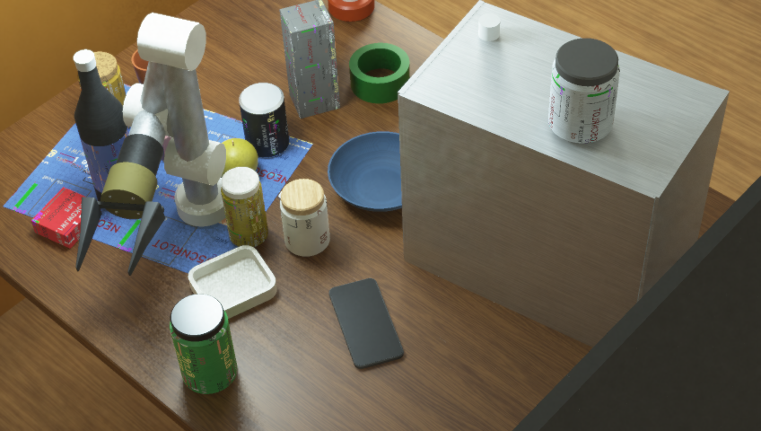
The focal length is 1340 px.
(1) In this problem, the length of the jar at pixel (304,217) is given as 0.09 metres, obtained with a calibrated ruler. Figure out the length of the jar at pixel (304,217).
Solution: 0.09 metres
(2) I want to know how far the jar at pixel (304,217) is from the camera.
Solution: 1.49 metres
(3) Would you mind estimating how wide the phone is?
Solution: 0.06 metres
